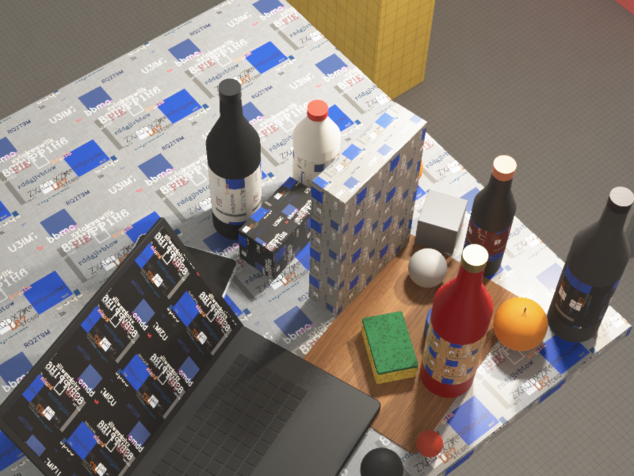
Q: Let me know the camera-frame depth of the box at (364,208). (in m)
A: 1.53
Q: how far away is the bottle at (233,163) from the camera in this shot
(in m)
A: 1.62
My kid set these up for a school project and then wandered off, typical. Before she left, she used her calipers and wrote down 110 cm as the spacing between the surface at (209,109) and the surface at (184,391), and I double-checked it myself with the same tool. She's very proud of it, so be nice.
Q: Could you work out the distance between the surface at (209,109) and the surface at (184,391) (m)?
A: 1.1
